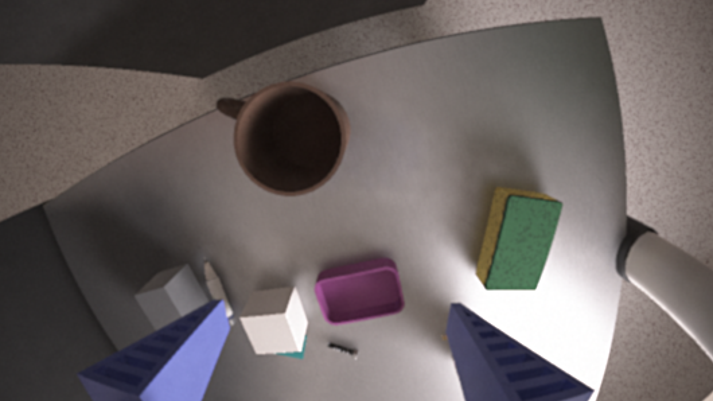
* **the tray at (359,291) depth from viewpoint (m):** 0.37
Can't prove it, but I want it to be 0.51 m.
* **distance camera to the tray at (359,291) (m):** 0.37
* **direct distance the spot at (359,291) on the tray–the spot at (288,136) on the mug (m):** 0.19
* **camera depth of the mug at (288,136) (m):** 0.32
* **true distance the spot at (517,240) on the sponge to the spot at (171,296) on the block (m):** 0.39
